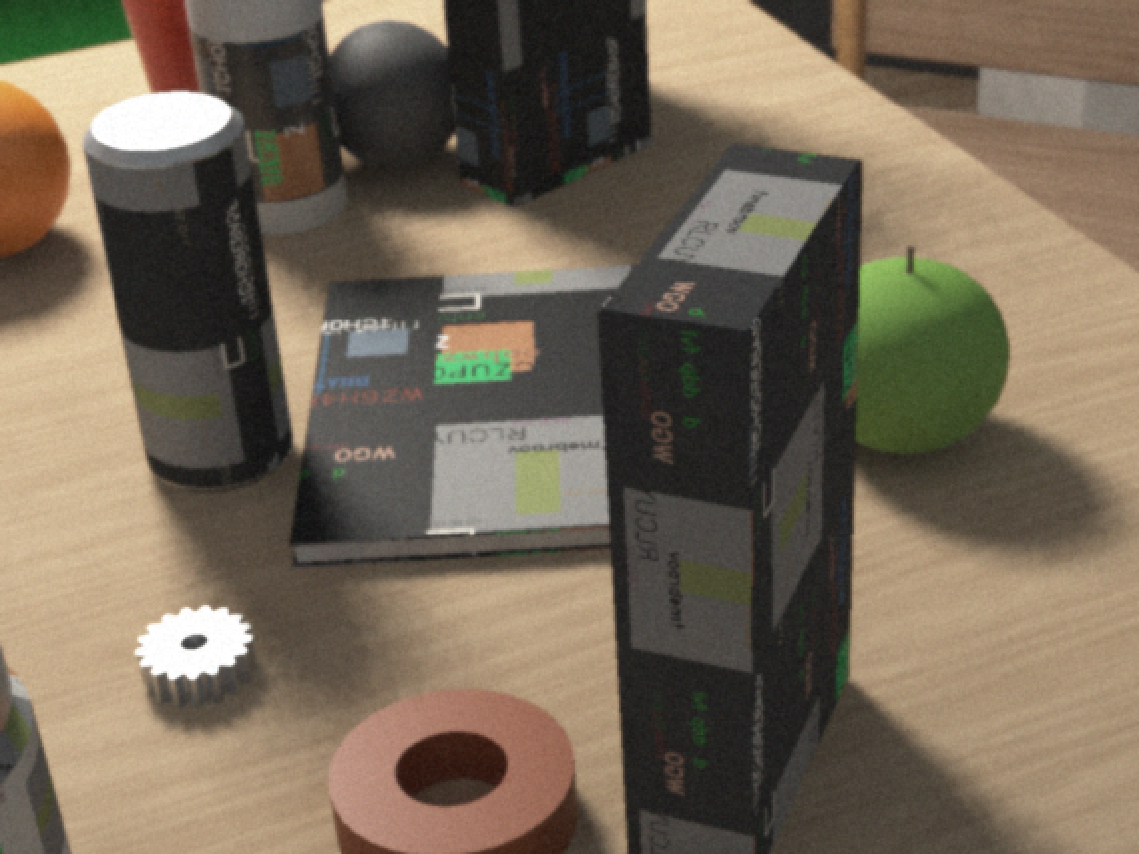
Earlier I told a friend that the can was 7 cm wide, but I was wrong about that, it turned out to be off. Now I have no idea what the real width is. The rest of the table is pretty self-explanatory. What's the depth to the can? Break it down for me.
Real span ≈ 5.1 cm
Edge pixels: (116, 307), (267, 277)
Apparent span = √((267 - 116)² + (307 - 277)²) = 154 px
Focal length ≈ 2060 px
Distance = focal length · real span / apparent span = 2060 · 5.1 / 154 = 68.2 cm
